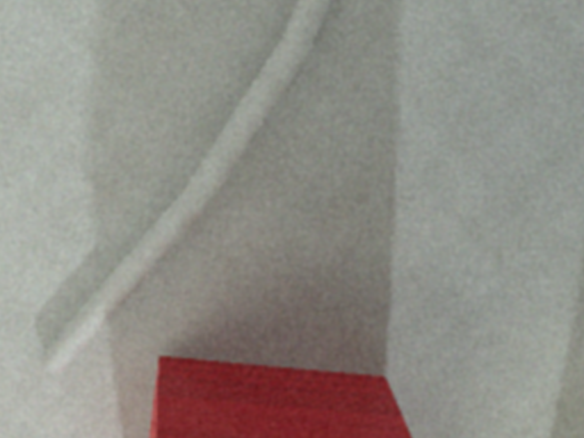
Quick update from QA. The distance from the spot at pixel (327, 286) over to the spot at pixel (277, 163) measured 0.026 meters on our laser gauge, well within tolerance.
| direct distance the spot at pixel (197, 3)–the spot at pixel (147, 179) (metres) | 0.033 |
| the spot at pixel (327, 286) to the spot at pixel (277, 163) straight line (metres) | 0.026 |
